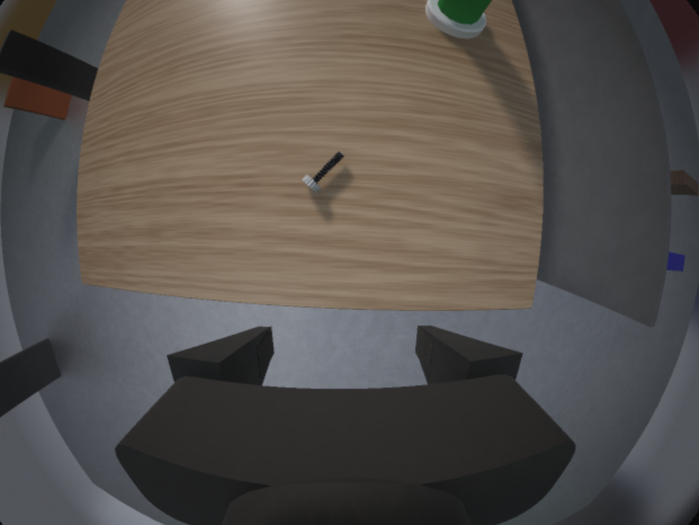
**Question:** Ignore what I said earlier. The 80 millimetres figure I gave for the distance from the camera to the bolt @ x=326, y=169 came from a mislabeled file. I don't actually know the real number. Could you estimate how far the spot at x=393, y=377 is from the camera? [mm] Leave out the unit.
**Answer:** 1347

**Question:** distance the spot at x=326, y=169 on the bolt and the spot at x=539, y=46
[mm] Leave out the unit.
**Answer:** 709

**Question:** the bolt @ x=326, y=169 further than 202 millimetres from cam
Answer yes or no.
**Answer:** yes

